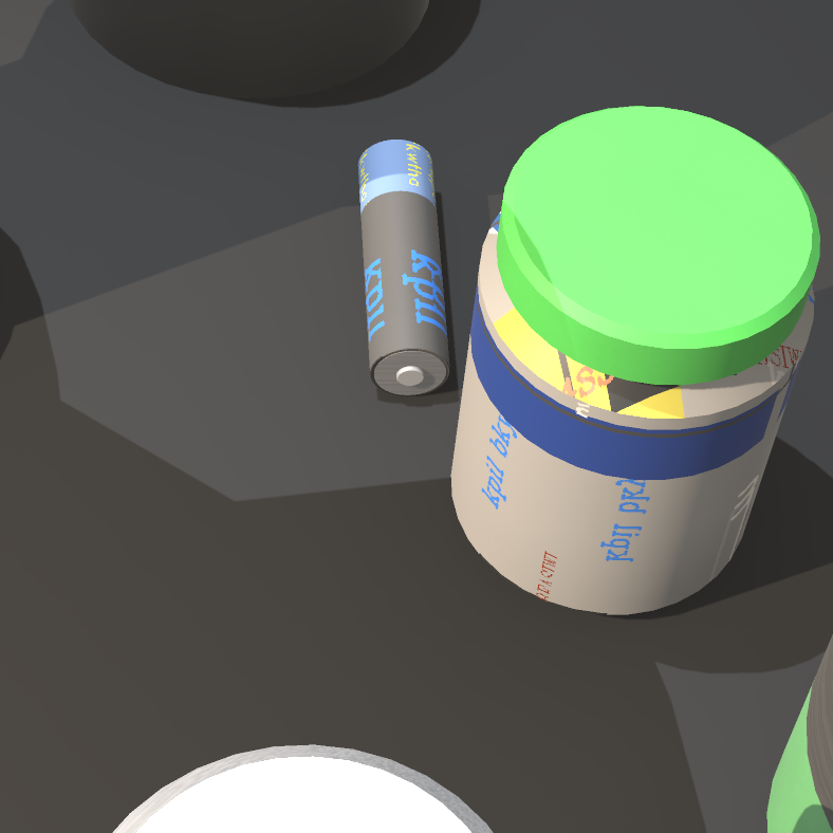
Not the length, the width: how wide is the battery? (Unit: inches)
0.7
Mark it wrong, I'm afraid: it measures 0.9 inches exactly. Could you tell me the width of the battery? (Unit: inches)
0.9
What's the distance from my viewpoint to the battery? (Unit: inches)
25.7
